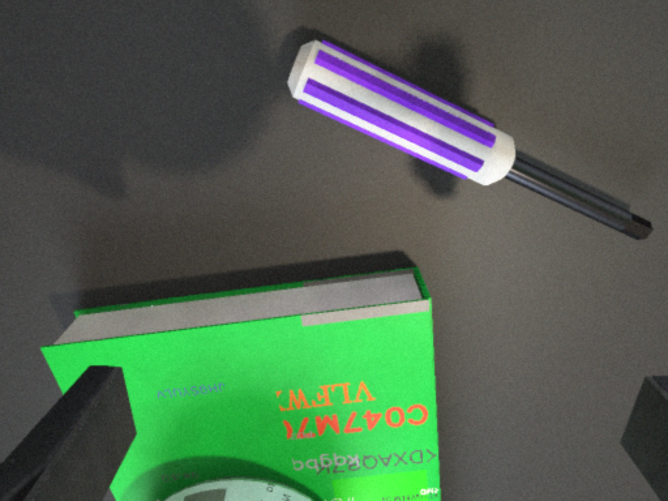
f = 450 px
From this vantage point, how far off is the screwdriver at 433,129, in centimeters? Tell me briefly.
The z-distance from the camera to the screwdriver at 433,129 is 13 cm.

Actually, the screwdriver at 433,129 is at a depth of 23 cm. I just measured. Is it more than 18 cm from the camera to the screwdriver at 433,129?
Yep.

